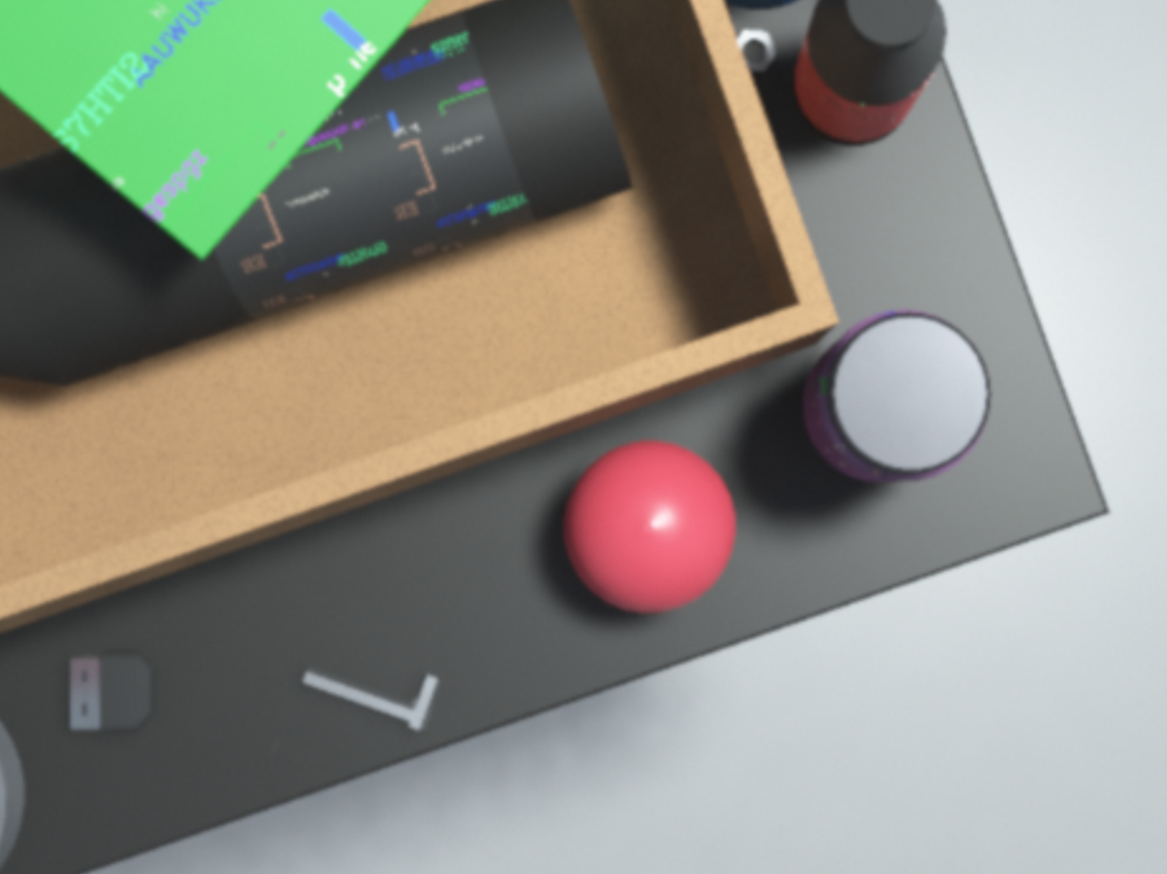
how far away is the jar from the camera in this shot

75.1 cm

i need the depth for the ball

80 cm

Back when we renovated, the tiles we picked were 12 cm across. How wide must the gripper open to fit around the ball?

6.4 cm

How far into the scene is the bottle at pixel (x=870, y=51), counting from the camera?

74.6 cm

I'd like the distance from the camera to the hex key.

85.3 cm

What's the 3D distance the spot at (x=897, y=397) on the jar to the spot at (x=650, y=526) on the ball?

11.3 cm

